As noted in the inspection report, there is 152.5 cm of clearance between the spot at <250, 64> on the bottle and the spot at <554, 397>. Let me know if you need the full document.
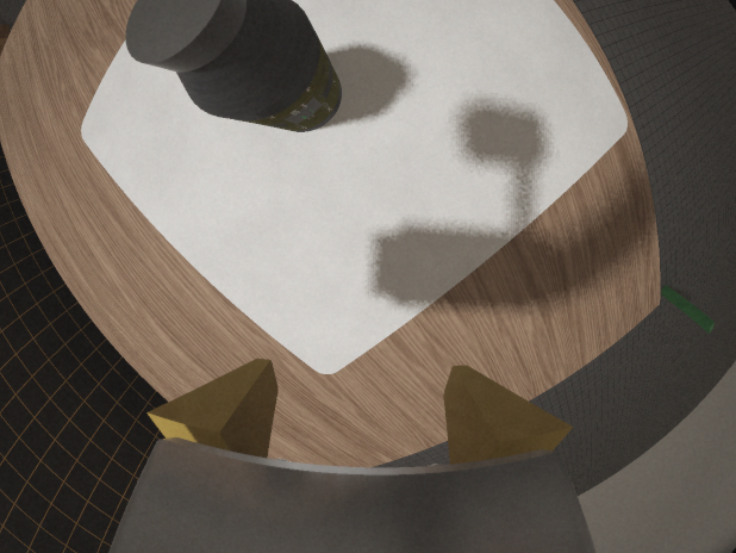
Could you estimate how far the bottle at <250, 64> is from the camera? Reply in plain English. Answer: The scene depth at the bottle at <250, 64> is 5.4 cm.
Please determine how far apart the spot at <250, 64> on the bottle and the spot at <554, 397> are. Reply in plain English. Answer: The straight-line distance between the spot at <250, 64> on the bottle and the spot at <554, 397> is 152.5 cm.
